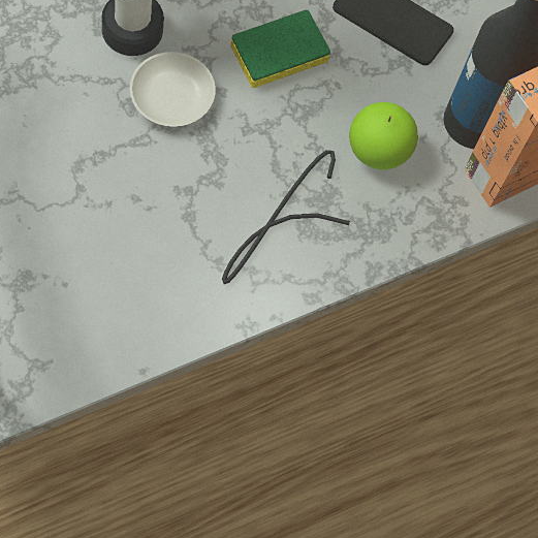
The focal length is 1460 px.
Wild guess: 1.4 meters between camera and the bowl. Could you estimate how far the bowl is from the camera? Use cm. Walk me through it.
Real size ≈ 10.1 cm
Edge pixels: (130, 83), (214, 95)
Size in pixels = √((214 − 130)² + (95 − 83)²) = 85 px
Depth = focal length × real size ÷ size in pixels = 1460 × 10.1 ÷ 85 = 173.5 cm
